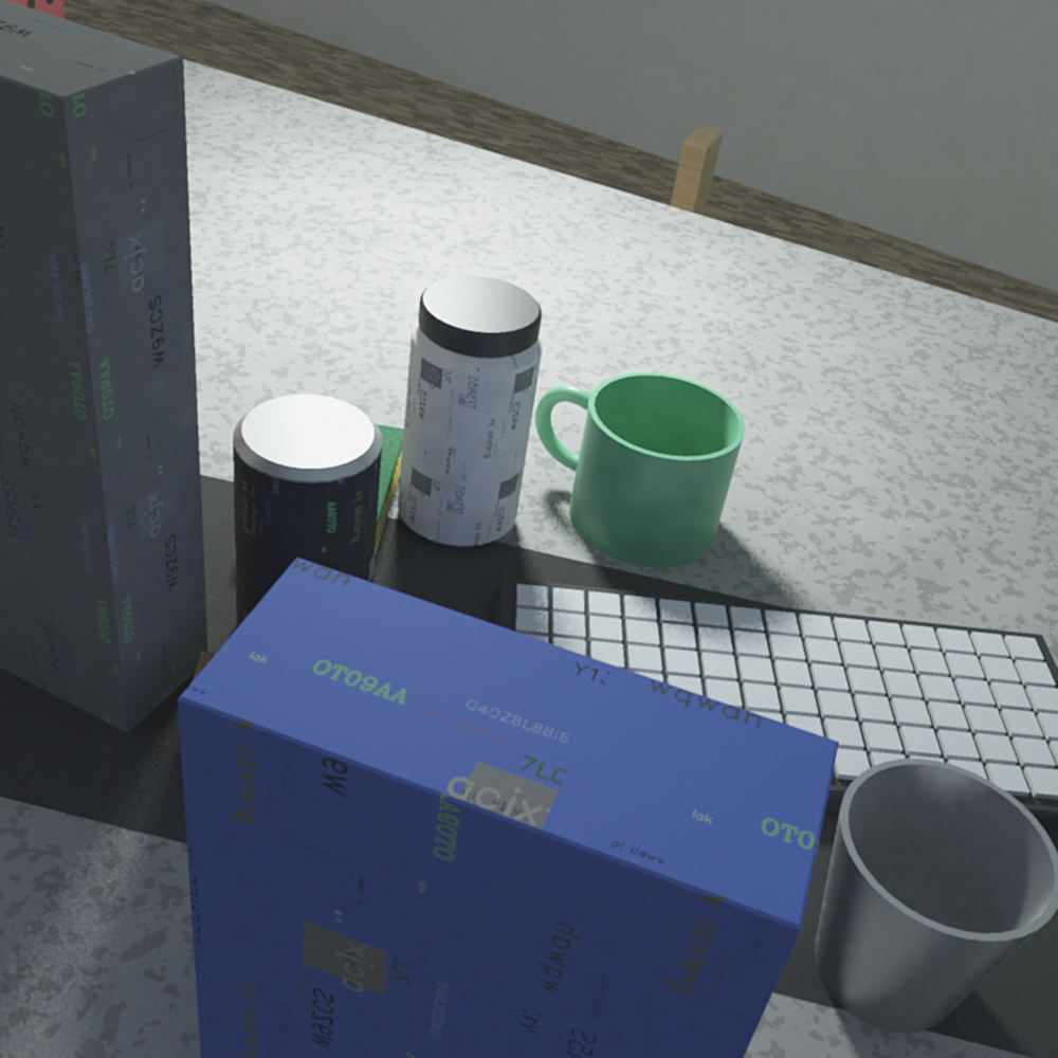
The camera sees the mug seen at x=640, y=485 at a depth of 27 inches.
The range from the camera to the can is 21 inches.
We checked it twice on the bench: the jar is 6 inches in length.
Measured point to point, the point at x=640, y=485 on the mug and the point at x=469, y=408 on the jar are 4 inches apart.
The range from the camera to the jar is 26 inches.
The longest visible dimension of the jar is 6 inches.
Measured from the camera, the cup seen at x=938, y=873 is 21 inches away.
